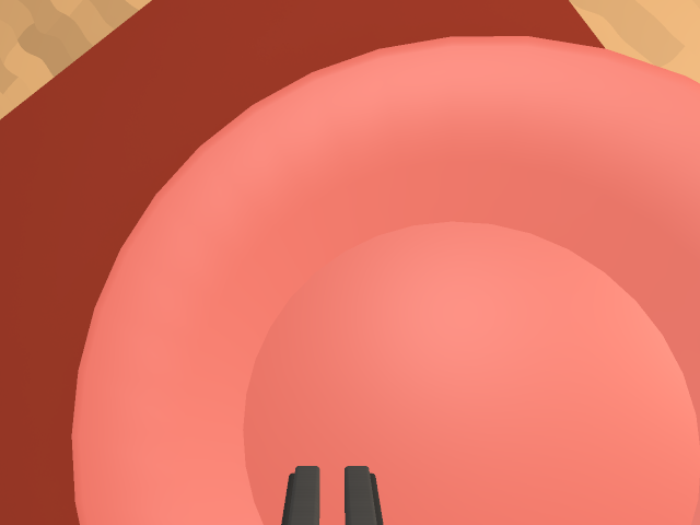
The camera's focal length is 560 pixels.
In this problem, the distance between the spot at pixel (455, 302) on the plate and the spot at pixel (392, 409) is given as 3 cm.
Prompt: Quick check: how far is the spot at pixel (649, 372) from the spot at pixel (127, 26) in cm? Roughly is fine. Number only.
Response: 16

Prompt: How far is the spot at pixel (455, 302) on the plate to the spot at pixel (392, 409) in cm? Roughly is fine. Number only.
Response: 3

